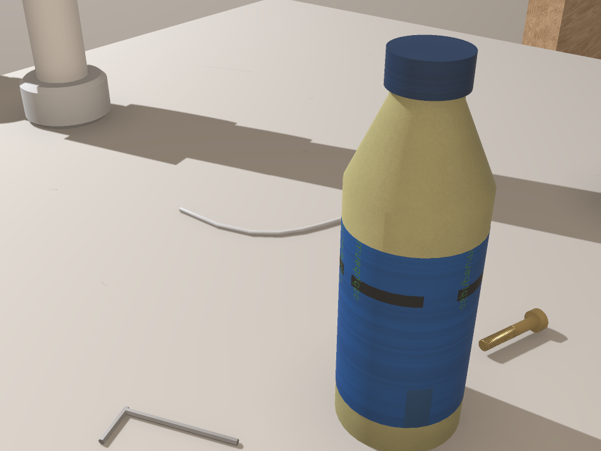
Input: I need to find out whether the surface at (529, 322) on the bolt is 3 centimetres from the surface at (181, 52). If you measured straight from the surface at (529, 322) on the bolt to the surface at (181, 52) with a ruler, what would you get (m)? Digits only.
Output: 0.528
